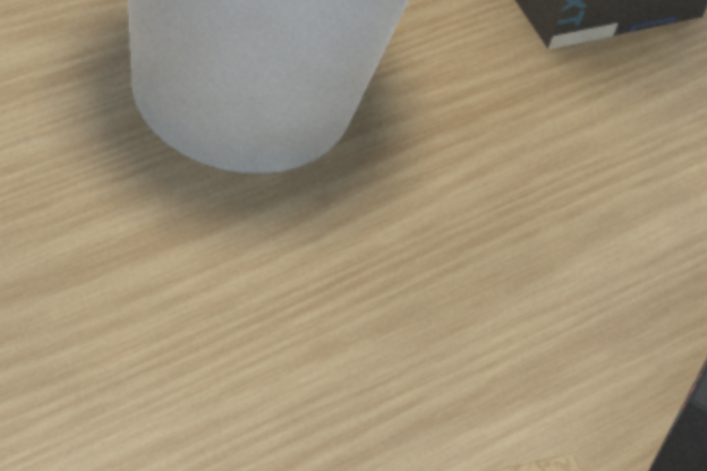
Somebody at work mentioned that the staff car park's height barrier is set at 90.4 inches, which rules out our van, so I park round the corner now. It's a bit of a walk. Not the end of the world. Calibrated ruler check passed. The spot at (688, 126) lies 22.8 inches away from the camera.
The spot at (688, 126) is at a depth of 22.8 inches.
